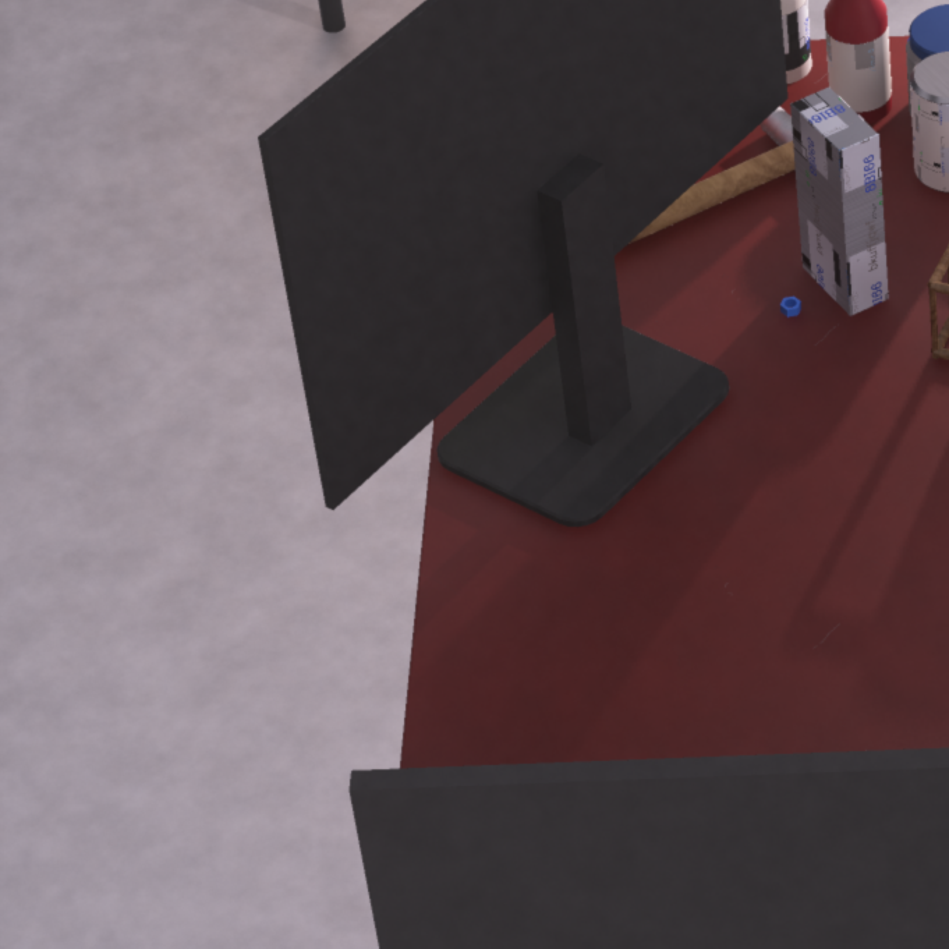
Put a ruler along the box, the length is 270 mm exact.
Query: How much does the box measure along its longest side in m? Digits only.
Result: 0.27
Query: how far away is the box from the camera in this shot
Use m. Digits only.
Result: 4.9
